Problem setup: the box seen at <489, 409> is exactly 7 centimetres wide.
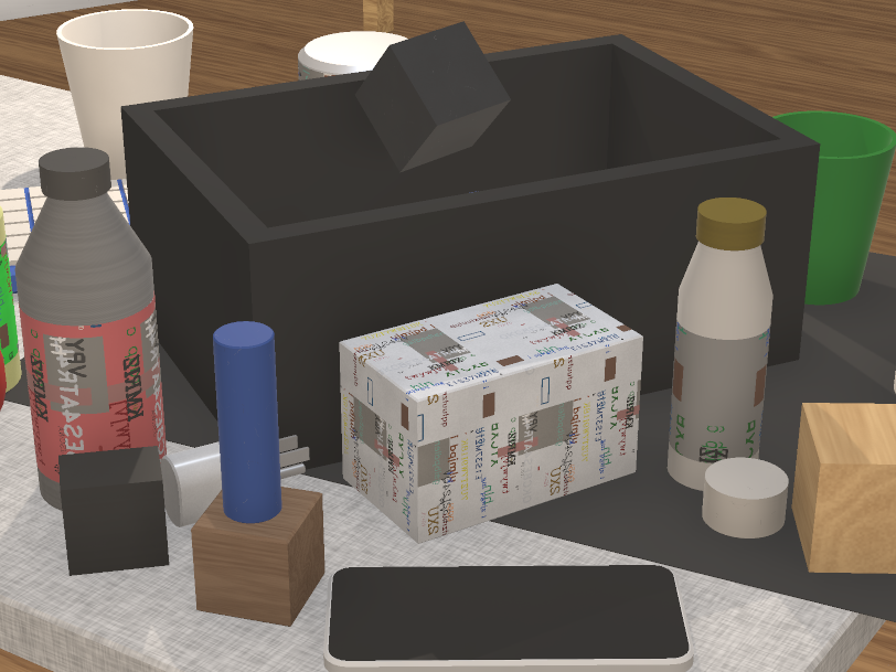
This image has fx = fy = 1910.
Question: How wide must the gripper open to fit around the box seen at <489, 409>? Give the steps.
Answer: Physical span ~ 7.0 cm (your figure)
Answer: 7.0 cm
